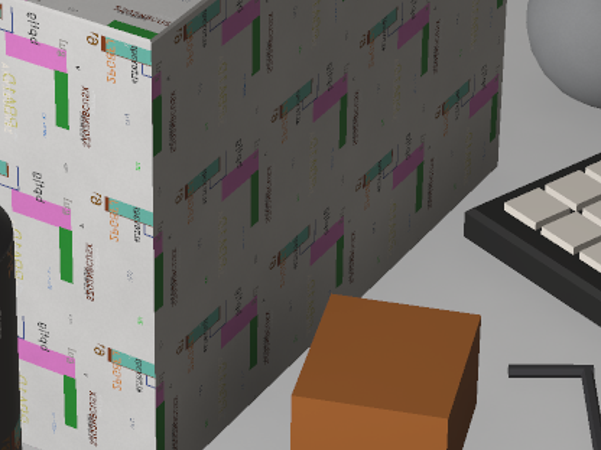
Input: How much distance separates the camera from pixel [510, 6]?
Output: 125.1 centimeters
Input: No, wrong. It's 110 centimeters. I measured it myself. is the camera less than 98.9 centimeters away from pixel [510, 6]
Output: nope
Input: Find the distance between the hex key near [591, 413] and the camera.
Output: 89.8 centimeters
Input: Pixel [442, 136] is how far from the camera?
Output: 96.6 centimeters
